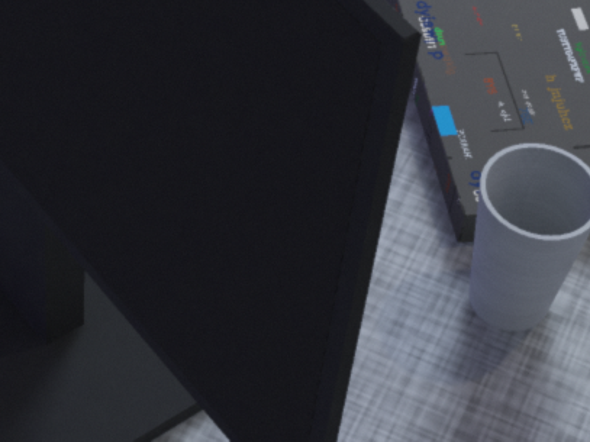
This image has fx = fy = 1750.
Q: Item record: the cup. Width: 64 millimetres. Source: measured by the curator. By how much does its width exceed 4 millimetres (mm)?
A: It works out to 60 millimetres.
